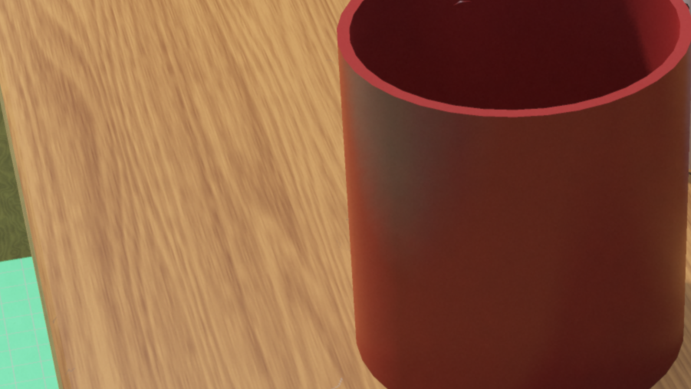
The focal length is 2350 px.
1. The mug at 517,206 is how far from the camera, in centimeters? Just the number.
53.5
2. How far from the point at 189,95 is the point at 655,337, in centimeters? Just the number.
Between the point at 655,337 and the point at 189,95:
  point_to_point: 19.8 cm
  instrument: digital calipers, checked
19.8
